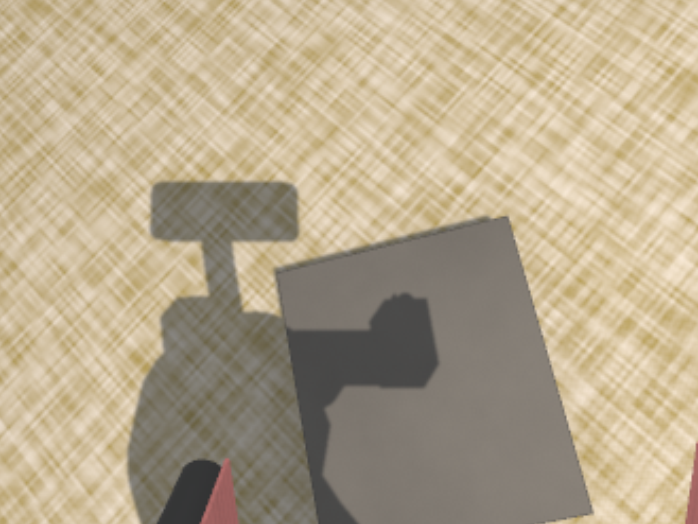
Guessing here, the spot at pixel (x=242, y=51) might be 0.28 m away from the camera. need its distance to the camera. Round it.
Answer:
0.35 m from the camera.
